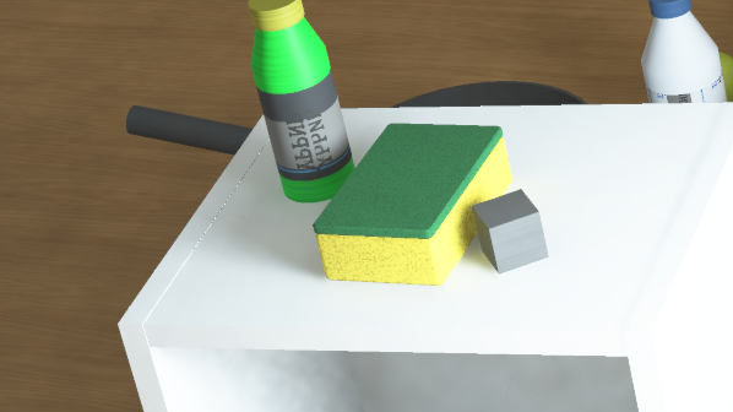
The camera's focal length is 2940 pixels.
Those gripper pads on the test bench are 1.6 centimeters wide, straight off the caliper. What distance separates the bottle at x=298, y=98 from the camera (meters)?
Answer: 1.67 m
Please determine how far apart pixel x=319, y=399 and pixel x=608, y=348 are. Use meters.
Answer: 0.36 m
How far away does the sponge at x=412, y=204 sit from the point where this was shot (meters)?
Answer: 1.6 m
